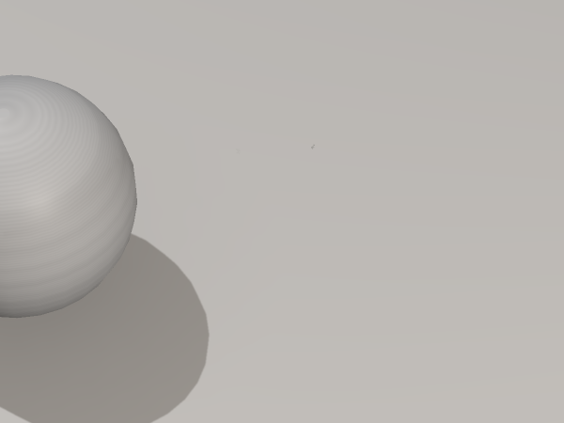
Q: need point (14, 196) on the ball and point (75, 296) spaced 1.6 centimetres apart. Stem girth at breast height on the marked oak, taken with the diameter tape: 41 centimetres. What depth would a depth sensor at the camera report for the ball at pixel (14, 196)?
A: About 48.4 centimetres
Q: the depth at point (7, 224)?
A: About 48.5 centimetres
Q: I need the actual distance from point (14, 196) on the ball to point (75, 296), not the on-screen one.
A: About 3.3 centimetres
